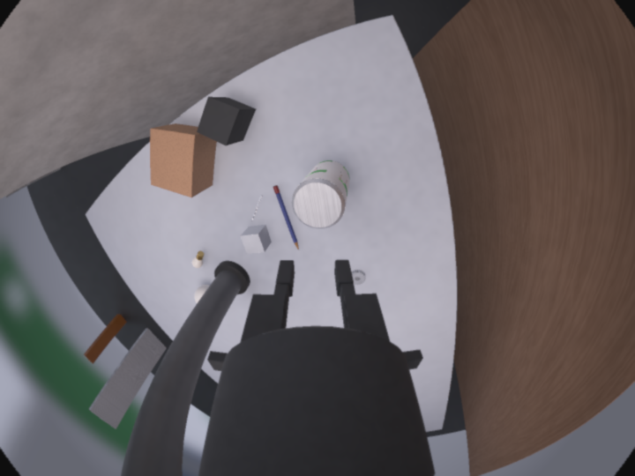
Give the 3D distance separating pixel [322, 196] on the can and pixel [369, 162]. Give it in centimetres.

14cm

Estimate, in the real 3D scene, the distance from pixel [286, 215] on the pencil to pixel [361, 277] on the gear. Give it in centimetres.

19cm

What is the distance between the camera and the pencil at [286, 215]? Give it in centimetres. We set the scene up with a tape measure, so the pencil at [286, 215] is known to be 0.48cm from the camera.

Roughly 42cm. The 0.48cm figure must have the wrong number or unit.

